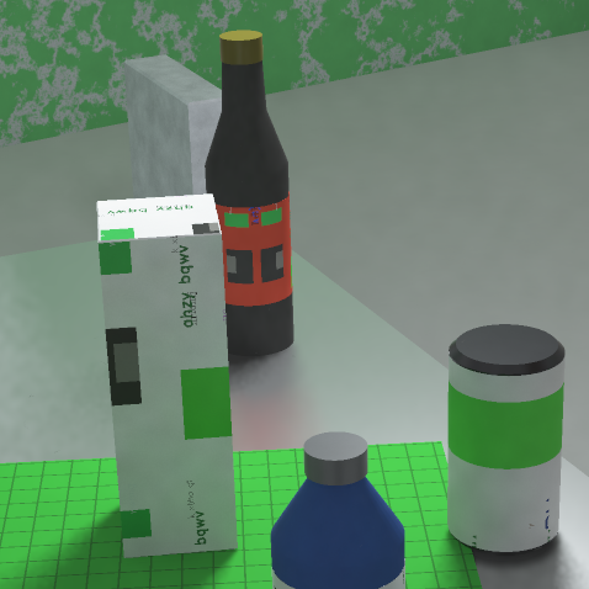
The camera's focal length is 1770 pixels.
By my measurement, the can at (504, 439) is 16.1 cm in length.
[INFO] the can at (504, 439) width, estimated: 7.8 cm
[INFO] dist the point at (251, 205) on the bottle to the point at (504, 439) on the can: 41 cm
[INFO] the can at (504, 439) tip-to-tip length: 16.1 cm
